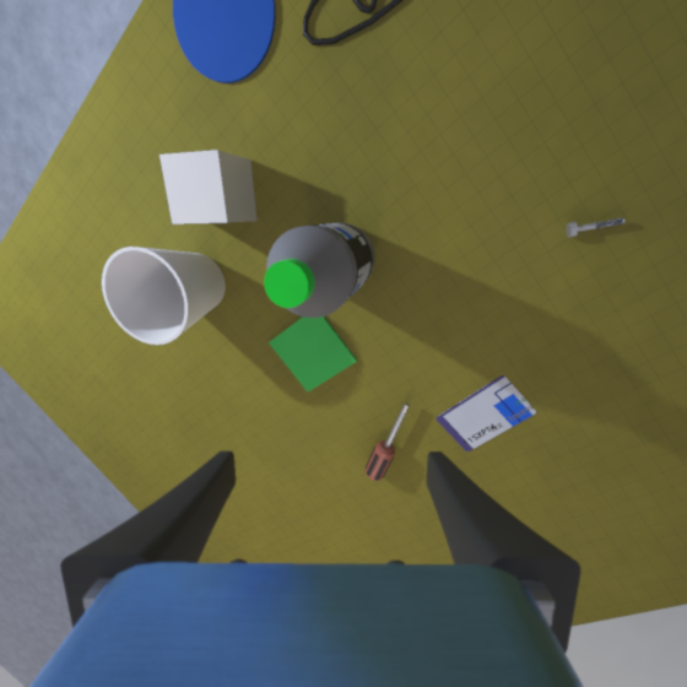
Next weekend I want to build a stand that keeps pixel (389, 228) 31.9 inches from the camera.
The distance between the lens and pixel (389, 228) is 13 inches.
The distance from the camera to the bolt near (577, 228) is 11.1 inches.
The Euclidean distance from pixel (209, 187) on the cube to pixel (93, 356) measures 12.9 inches.
